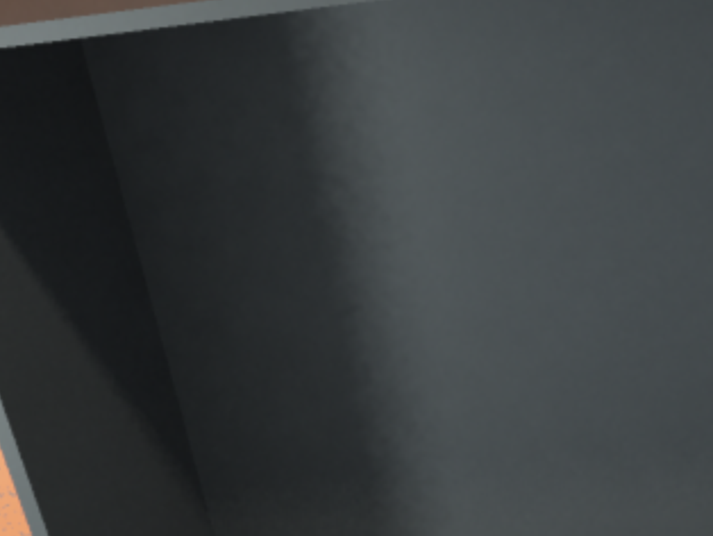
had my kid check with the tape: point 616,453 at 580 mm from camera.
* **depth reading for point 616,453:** 580 mm
